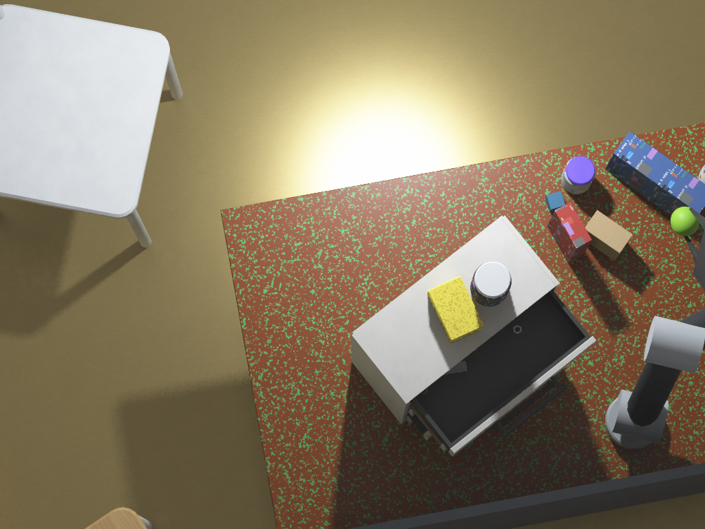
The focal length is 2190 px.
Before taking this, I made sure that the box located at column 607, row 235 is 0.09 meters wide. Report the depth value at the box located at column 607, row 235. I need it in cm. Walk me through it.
Actual size ~ 9.0 cm (given)
Edges: (588, 223), (623, 247)
Apparent size = sqrt((623 - 588)**2 + (247 - 223)**2) = 42 px
Depth = focal length * actual size / apparent size = 2190 * 9.0 / 42 = 469.3 cm
